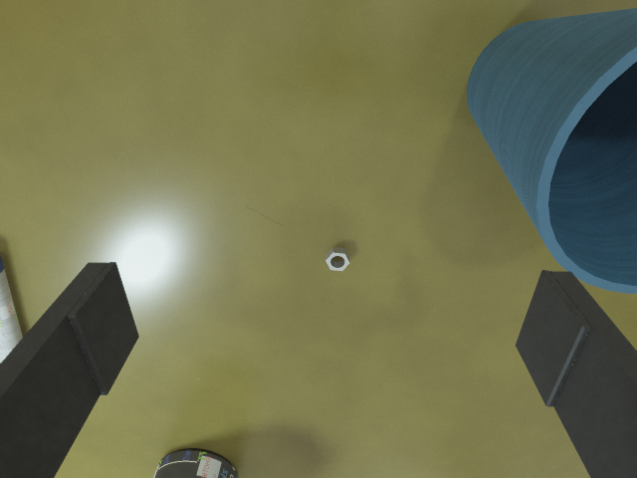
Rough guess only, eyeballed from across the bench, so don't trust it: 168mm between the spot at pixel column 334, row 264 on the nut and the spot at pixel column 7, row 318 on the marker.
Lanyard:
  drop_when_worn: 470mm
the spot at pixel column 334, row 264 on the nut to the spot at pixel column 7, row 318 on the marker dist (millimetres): 224
